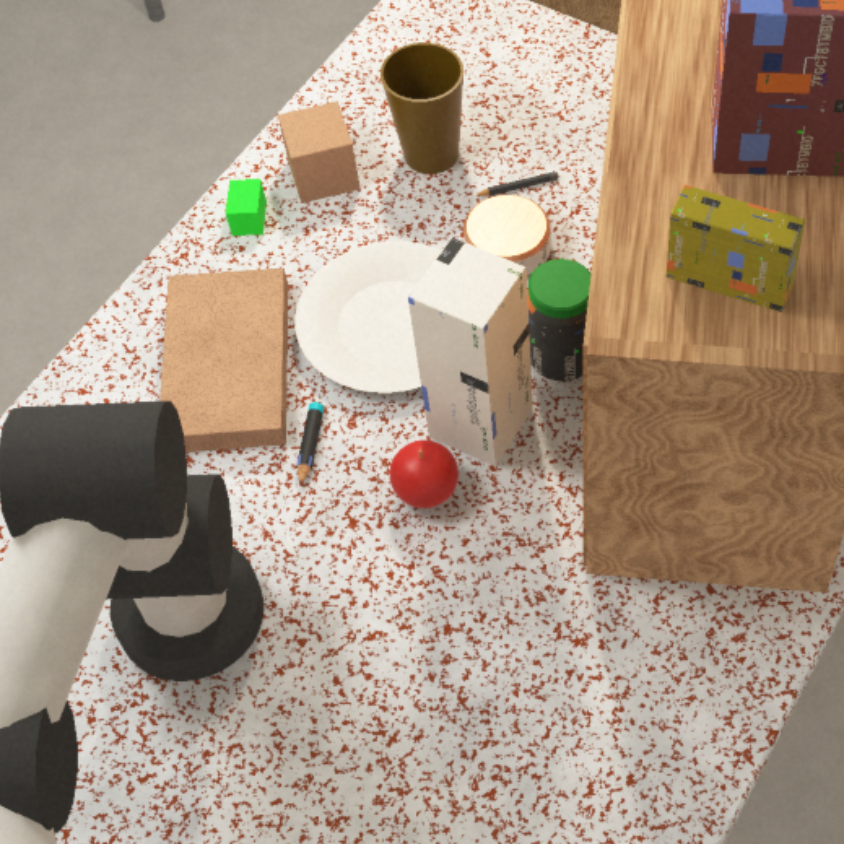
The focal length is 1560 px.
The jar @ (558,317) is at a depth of 1.37 m.
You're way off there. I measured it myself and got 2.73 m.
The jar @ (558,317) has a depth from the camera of 2.73 m.
